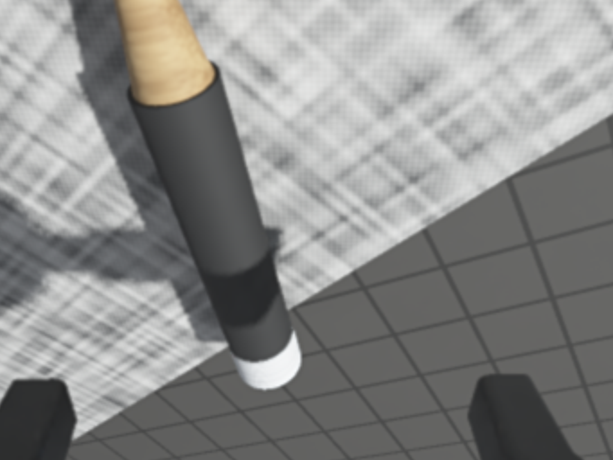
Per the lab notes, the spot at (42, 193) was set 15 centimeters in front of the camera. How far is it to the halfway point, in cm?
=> 7.5 centimetres
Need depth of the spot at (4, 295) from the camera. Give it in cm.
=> ~17.9 centimetres
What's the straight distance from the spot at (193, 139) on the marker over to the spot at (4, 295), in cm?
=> ~10.1 centimetres
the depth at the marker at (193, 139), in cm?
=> ~11.4 centimetres
